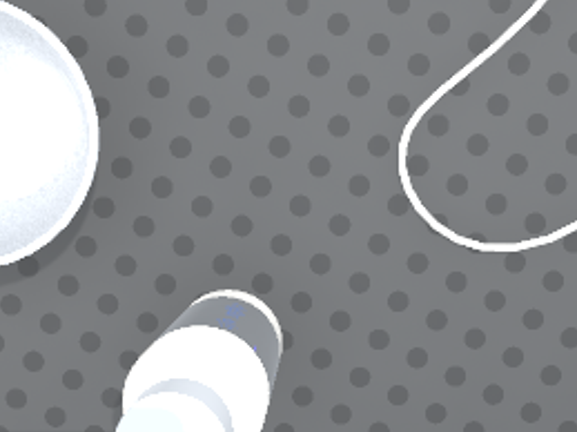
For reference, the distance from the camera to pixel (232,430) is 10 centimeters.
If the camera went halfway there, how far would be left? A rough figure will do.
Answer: That comes to 5 centimeters.
